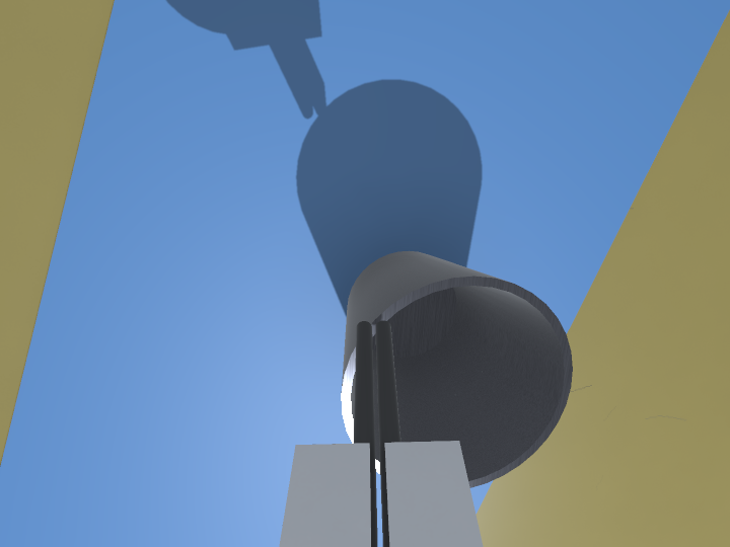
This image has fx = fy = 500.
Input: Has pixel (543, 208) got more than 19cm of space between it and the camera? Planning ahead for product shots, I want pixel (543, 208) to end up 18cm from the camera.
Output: Yes
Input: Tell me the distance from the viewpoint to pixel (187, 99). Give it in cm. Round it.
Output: About 20cm
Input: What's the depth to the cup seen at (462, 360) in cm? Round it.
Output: About 22cm
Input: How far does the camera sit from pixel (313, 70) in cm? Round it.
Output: About 20cm
